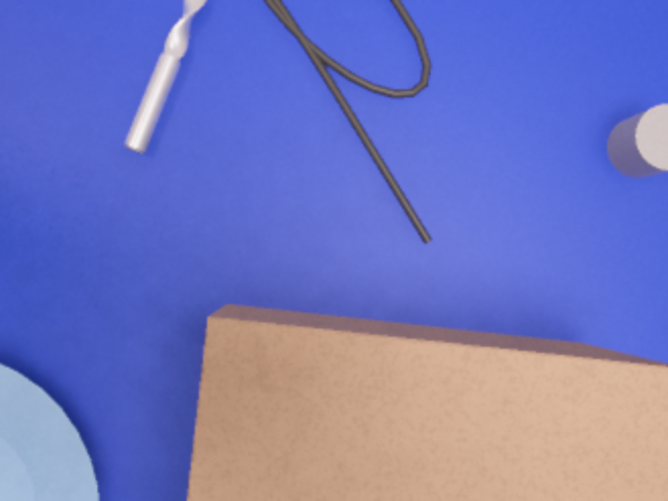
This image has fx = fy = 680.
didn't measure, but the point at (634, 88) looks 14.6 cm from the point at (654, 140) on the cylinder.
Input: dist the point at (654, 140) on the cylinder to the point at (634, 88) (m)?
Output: The vector from the point at (654, 140) on the cylinder to the point at (634, 88) has a length of 0.04 m.
